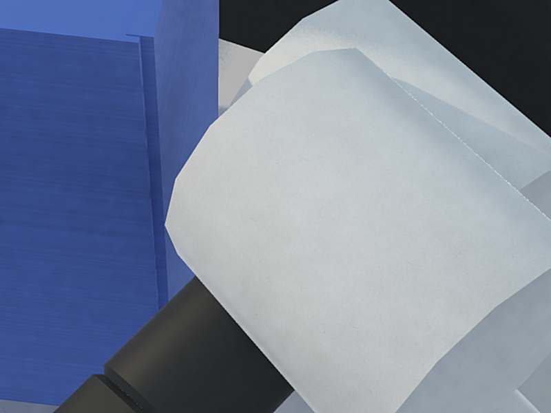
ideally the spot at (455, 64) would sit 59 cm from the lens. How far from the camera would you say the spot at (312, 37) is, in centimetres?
44.2

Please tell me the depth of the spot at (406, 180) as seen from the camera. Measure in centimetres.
35.6

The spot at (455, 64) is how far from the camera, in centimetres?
44.6

